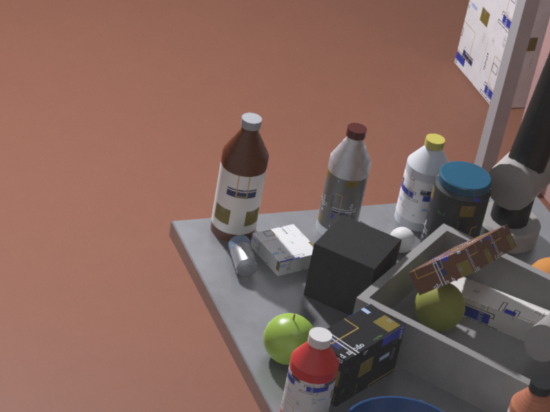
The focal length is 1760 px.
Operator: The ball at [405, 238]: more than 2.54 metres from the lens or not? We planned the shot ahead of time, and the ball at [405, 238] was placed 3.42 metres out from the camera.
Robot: Yep.
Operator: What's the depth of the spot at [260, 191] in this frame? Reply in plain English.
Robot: The depth at the spot at [260, 191] is 3.35 metres.
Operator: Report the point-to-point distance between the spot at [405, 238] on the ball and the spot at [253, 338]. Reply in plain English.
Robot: The segment joining the spot at [405, 238] on the ball and the spot at [253, 338] has a length of 0.43 metres.
